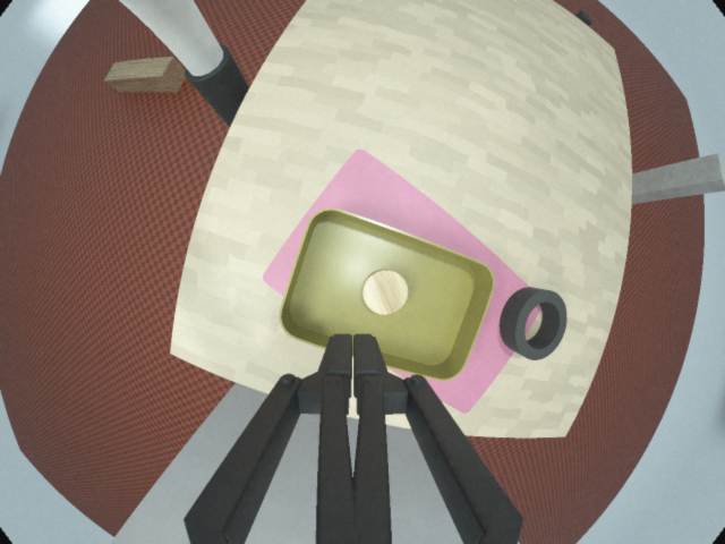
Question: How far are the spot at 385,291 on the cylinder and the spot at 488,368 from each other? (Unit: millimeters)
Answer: 228 mm

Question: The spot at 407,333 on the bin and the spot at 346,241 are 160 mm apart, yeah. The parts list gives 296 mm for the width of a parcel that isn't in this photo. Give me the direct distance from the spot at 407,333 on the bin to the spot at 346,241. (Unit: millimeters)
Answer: 160 mm

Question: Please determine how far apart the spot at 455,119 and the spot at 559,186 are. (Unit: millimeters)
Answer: 232 mm

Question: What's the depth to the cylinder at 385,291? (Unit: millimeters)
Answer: 368 mm

